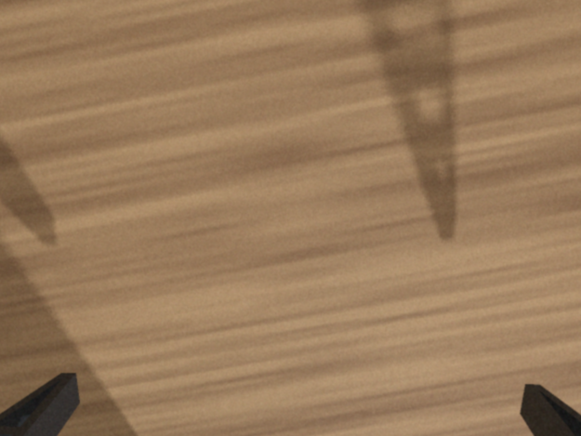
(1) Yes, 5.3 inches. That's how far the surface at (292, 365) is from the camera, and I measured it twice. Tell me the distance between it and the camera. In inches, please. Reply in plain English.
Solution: According to the information above, 5.3 inches.
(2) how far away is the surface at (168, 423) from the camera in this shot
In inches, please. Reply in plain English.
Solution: The camera is 5.5 inches from the surface at (168, 423).
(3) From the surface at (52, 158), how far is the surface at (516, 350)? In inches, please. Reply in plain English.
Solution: It comes to 5.4 inches.
